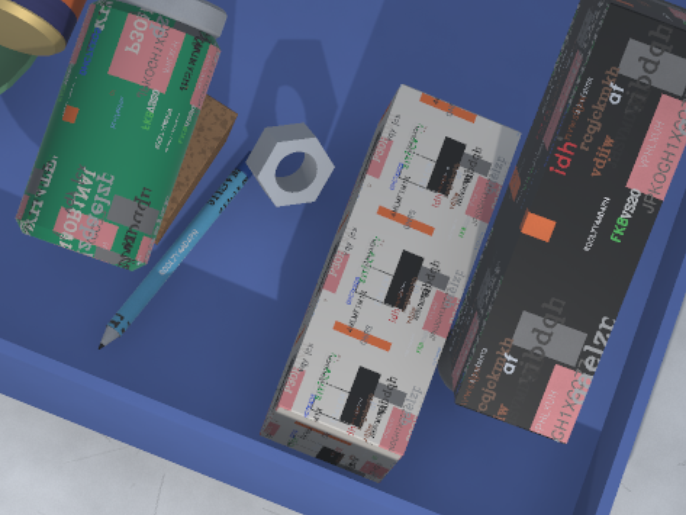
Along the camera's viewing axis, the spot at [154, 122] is 1.67 m out.
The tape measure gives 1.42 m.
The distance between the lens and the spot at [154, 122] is 1.42 m.
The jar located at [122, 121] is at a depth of 1.42 m.
